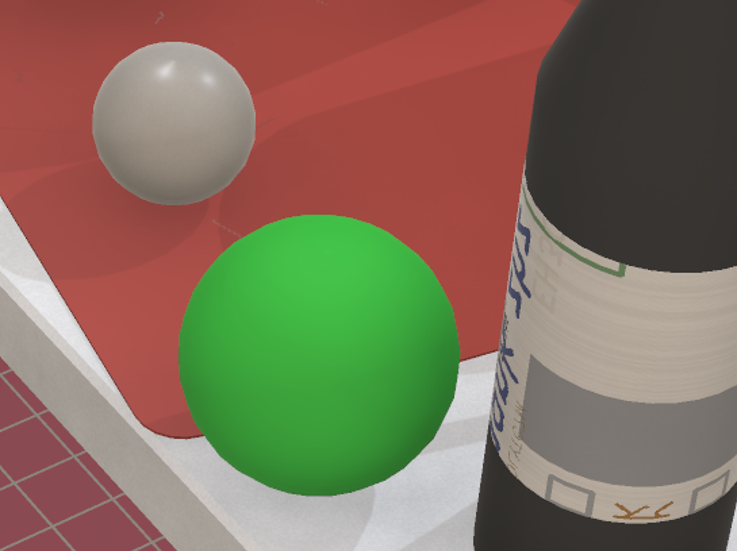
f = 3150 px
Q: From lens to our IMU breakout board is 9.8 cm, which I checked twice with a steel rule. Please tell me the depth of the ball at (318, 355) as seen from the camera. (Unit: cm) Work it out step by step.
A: Actual size: about 6.5 cm
Edge pixels: (193, 292), (443, 417)
Apparent size = sqrt((443 - 193)^2 + (417 - 292)^2) = 280 px
Distance from the camera = focal length * actual size / apparent size = 3150 * 6.5 / 280 = 73.1 cm
